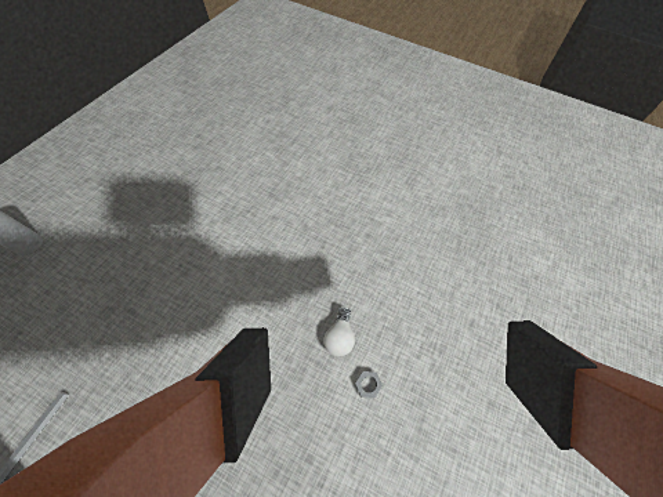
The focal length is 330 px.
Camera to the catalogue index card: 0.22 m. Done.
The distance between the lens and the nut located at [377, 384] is 0.262 m.
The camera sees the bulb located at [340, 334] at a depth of 0.267 m.
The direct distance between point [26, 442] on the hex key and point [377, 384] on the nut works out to 0.256 m.
